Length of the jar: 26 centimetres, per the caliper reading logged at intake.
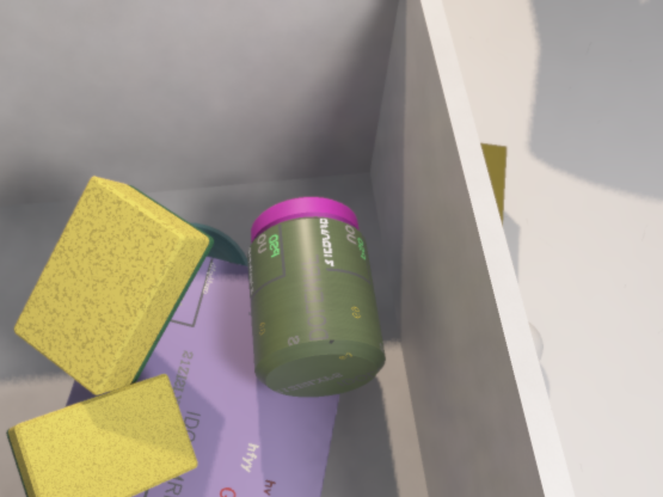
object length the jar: 26 centimetres
